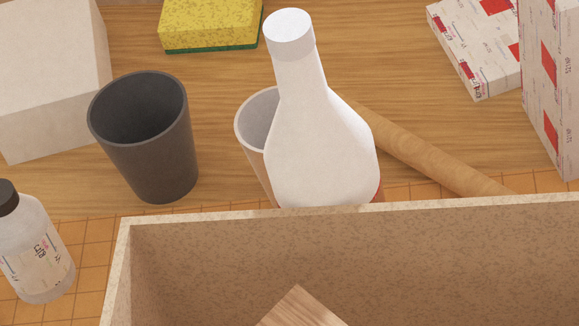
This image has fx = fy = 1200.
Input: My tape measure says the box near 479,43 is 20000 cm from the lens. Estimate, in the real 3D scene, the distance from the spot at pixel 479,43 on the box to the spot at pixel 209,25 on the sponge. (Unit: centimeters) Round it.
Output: That's roughly 26 cm.
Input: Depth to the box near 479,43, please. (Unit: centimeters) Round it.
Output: It looks closer to 109 cm, so I'd double-check that 20000 cm.
